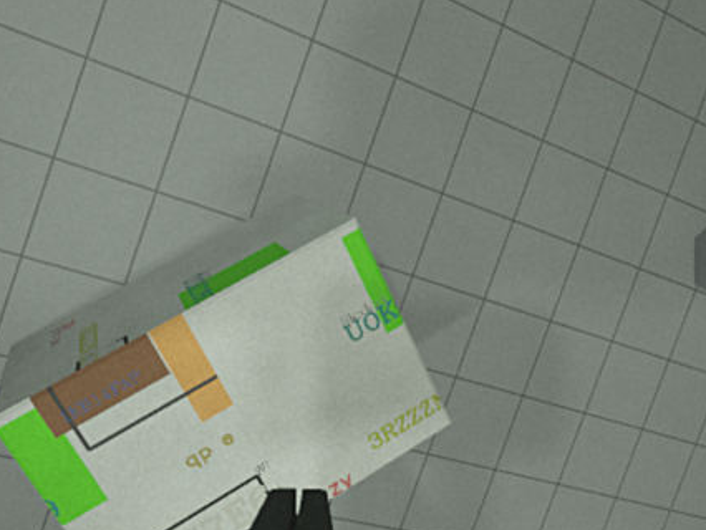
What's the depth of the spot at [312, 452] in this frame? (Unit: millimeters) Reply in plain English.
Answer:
Roughly 158 millimeters from the viewpoint.
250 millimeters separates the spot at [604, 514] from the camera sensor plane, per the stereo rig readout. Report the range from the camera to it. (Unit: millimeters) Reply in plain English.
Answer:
250 millimeters, going by the figure you gave.
